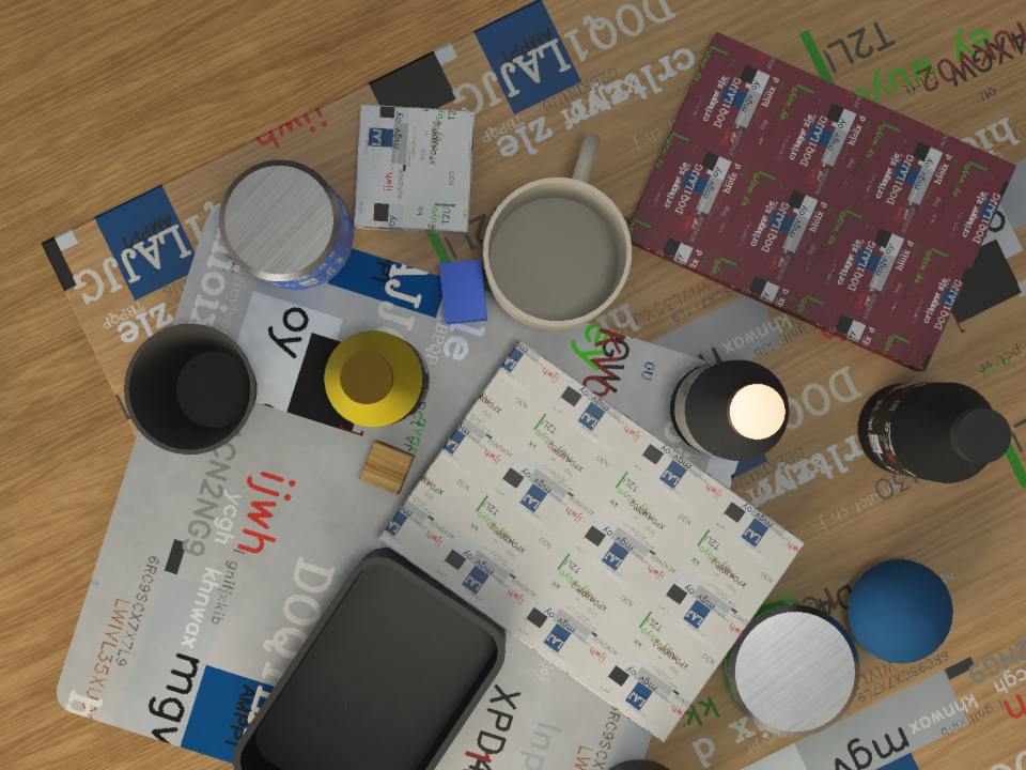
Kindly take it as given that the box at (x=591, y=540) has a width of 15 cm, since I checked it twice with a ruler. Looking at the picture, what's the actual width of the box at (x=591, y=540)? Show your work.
Real size ≈ 15.0 cm, as given
There's nothing to calculate: the width is 15.0 cm.
